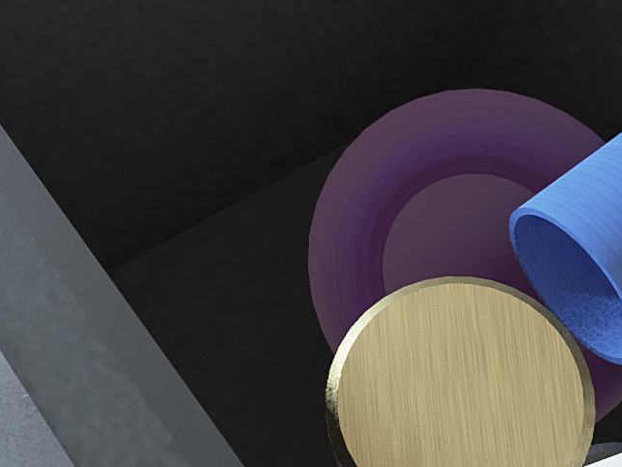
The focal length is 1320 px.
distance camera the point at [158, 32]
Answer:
53.6 cm
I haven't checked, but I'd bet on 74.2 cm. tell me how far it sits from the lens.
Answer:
53.6 cm
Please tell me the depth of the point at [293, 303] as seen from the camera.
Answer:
64.1 cm
